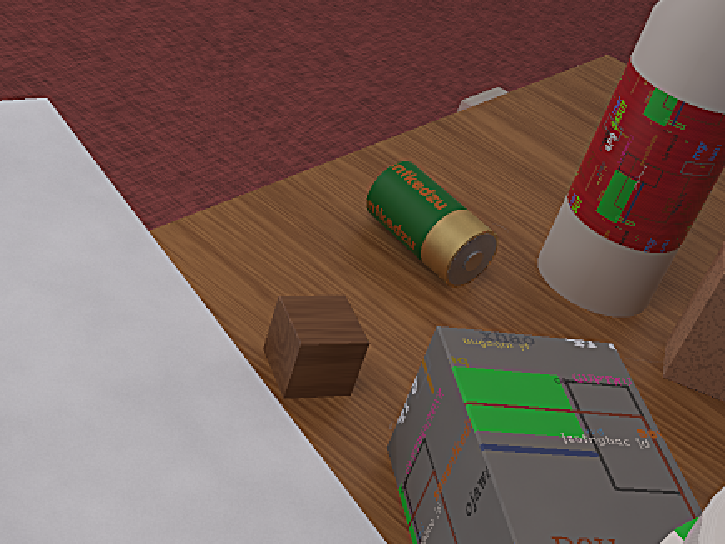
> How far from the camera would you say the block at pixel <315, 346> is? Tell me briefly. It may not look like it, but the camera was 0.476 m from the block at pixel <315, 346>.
I'll go with the given 0.476 m.
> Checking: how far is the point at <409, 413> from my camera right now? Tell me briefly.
0.461 m.
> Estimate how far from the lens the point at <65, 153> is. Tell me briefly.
It's 0.598 m away.
